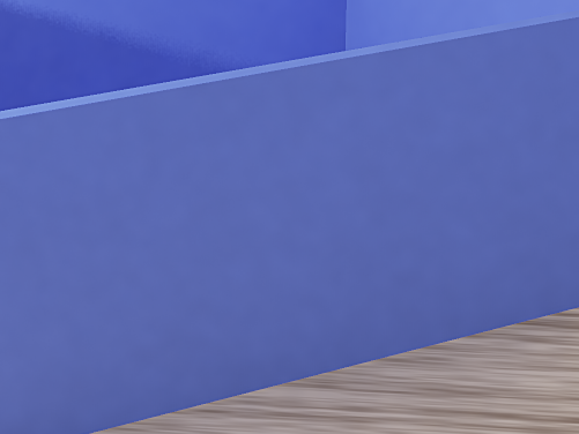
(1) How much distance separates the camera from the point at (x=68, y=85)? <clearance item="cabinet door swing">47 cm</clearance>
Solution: Roughly 92 cm from the viewpoint.
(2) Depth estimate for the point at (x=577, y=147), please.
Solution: Around 72 cm.
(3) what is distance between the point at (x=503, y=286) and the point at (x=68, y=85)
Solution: About 33 cm, straight-line.
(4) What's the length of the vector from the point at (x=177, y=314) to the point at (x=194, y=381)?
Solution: I get 4 cm.
